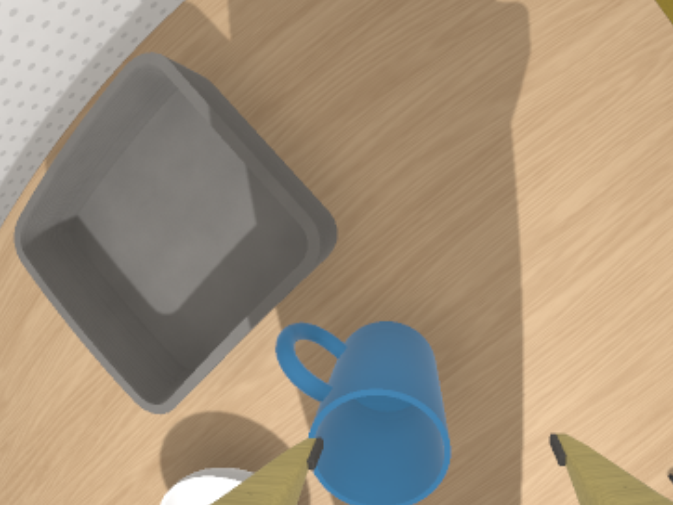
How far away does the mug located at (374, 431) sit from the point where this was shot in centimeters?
about 28.2 cm
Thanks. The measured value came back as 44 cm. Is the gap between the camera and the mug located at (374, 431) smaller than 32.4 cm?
no
